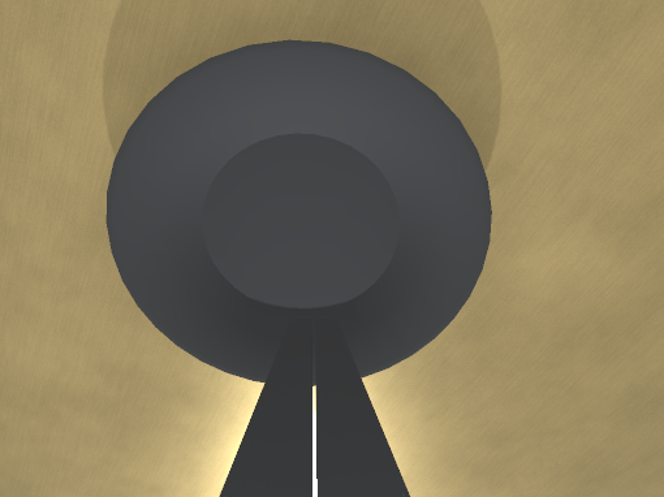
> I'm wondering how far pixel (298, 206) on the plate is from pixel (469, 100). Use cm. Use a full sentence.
From pixel (298, 206) on the plate to pixel (469, 100) it is 7.8 cm.
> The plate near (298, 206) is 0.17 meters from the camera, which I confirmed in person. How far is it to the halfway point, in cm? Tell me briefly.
It works out to 8.5 cm.
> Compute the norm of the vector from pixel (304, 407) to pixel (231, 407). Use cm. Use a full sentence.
Measured in 3D, the distance from pixel (304, 407) to pixel (231, 407) is 15.4 cm.
